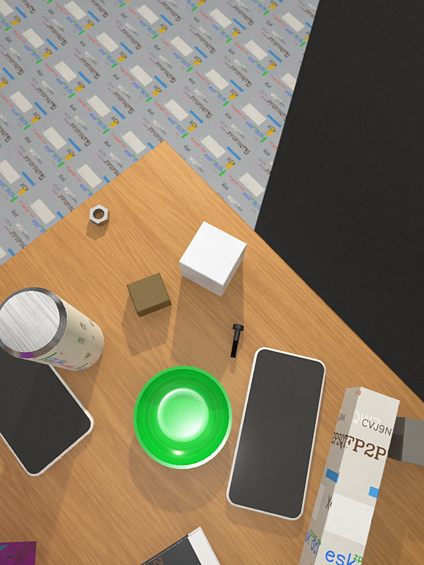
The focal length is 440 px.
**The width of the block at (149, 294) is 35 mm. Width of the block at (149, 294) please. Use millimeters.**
35 mm

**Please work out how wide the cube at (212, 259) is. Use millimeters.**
52 mm

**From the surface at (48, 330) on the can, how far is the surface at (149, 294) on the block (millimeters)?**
136 mm

